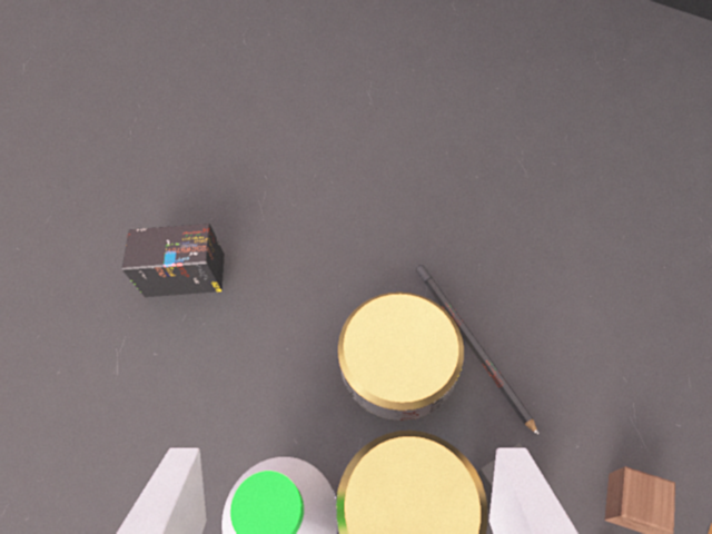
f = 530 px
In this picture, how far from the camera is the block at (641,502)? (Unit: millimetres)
Around 311 mm.

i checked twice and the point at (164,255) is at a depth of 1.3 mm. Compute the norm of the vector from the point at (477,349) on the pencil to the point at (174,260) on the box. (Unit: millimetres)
Around 229 mm.

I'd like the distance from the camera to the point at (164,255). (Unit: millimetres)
About 388 mm, going by the photo. Is 1.3 mm a typo?

